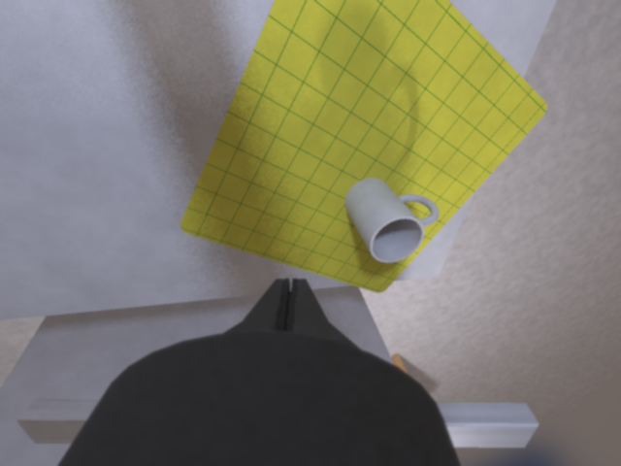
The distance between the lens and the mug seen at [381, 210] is 0.337 meters.
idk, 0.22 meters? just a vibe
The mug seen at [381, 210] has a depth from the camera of 0.337 meters.
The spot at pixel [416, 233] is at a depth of 0.353 meters.
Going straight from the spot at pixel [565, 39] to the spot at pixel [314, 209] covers 1.62 meters.
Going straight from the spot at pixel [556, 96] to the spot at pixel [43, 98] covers 1.923 meters.
